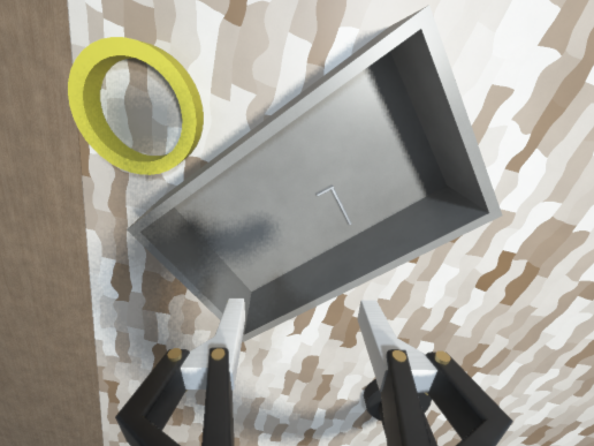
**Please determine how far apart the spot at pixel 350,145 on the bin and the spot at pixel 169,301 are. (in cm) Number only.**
26.7

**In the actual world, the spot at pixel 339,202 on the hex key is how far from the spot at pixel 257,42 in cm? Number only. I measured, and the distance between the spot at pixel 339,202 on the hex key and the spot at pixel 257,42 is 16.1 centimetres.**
16.1

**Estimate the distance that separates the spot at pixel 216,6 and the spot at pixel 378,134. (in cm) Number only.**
17.2

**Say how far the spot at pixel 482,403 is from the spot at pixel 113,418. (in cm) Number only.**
61.7

